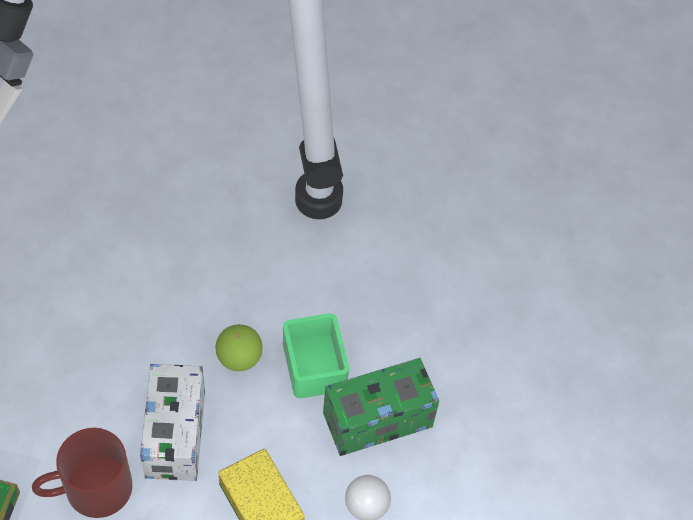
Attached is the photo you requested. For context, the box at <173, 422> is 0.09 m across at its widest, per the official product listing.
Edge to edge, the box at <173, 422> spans 0.09 m.
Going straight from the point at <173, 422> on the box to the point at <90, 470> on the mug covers 0.17 m.
